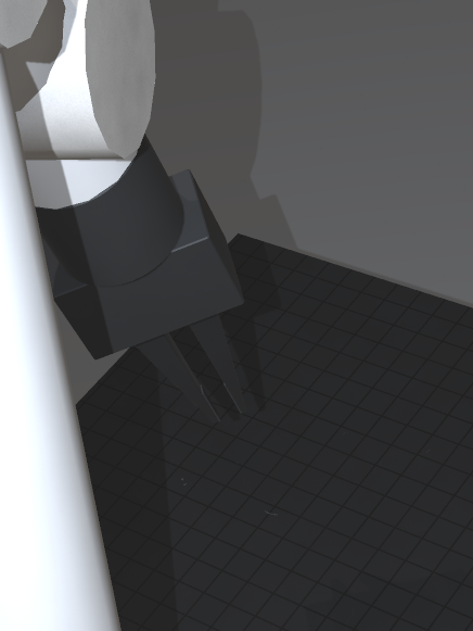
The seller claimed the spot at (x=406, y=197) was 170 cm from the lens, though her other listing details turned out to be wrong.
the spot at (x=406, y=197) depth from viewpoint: 254.8 cm
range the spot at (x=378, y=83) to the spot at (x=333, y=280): 137.7 cm
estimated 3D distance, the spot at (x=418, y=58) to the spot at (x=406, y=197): 32.7 cm
